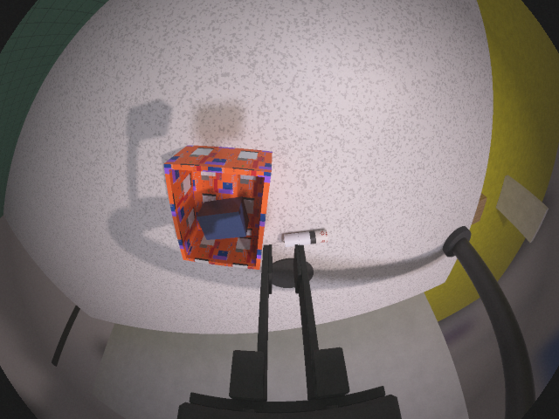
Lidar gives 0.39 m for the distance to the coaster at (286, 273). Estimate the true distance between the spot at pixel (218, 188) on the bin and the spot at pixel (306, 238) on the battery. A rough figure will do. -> 0.16 m
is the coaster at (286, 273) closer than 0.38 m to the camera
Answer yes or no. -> no
